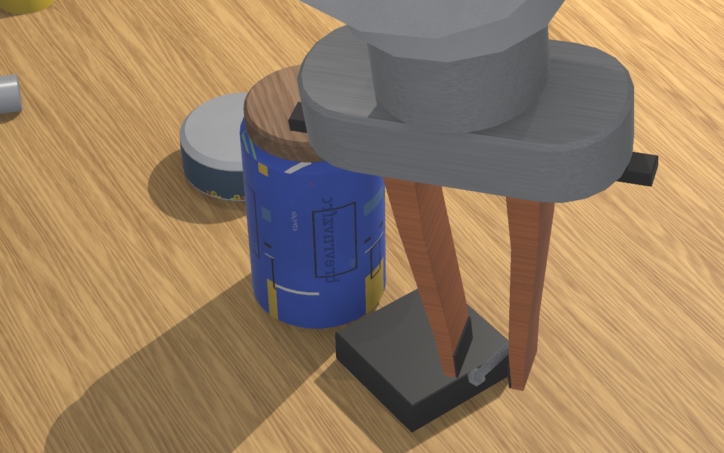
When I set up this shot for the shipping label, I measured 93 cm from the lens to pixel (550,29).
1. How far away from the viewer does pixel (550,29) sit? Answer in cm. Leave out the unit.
93
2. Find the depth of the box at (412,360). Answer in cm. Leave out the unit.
71
